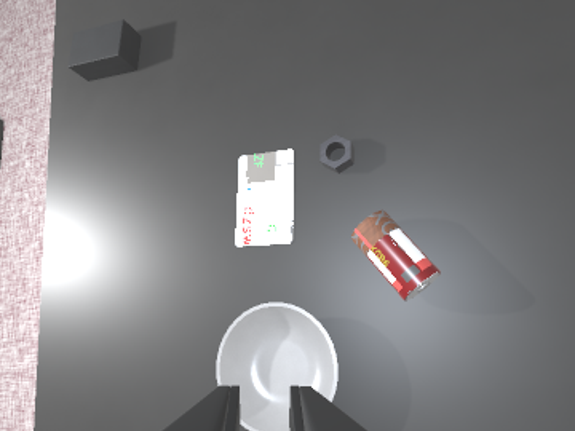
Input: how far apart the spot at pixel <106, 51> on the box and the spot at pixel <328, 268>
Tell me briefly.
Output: Approximately 33.1 centimeters.
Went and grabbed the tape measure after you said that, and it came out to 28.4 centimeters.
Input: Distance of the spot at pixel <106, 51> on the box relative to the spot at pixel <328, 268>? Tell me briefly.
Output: 28.4 centimeters, going by the figure you gave.
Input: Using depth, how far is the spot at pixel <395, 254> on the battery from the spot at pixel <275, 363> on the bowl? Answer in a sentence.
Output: I get 11.2 centimeters.
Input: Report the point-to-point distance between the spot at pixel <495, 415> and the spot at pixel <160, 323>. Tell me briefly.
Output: Straight line: 23.9 centimeters.
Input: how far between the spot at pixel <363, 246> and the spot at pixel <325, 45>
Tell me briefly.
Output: Straight line: 17.2 centimeters.
